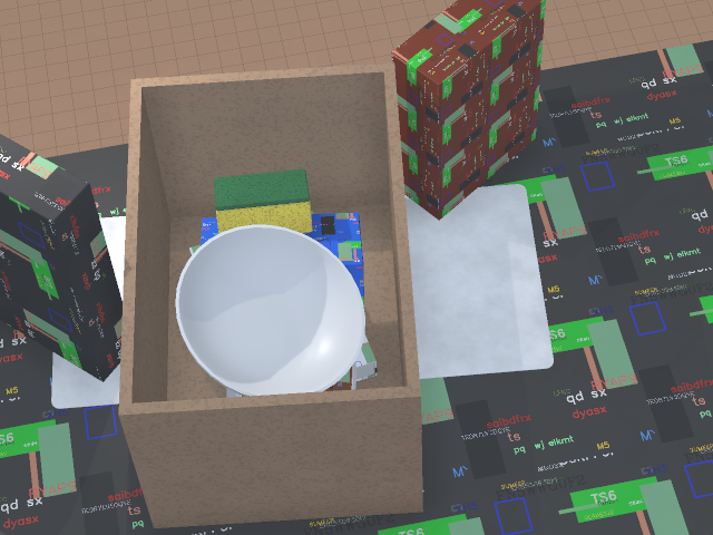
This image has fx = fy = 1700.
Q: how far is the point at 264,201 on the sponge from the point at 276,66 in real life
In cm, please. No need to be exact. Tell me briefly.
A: Just about 148 centimeters.
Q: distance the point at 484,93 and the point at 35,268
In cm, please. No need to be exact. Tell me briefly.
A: 48 centimeters or so.
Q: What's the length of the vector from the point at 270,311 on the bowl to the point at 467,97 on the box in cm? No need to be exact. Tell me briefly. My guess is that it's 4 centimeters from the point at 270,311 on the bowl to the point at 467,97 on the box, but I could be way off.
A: About 31 centimeters, straight-line.
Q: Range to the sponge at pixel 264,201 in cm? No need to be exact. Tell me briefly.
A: Close to 162 centimeters.
